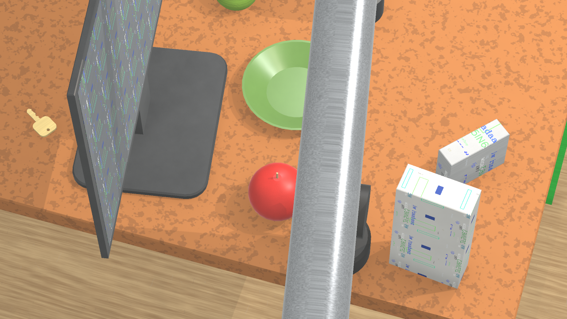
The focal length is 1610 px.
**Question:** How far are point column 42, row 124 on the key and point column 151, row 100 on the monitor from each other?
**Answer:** 0.14 m

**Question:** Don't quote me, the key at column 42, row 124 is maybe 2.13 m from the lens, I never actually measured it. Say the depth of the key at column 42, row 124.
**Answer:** 2.05 m

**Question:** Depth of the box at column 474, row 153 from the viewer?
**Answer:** 1.94 m

